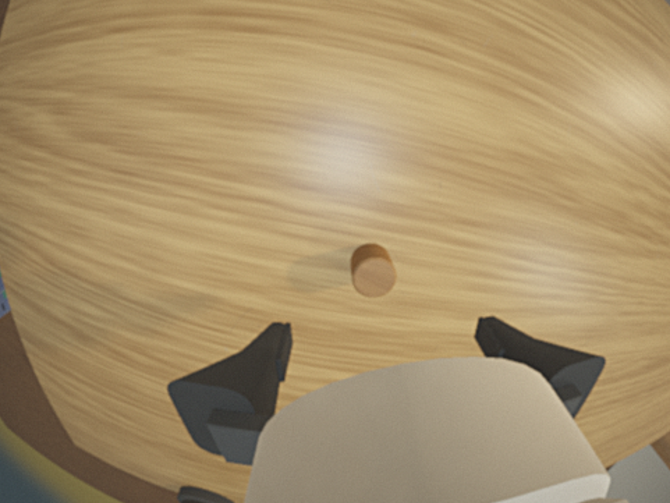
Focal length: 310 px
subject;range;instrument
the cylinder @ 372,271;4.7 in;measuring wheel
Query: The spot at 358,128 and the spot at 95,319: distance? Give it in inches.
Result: Approx. 7.7 in
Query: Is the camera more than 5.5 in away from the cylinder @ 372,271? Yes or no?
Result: No
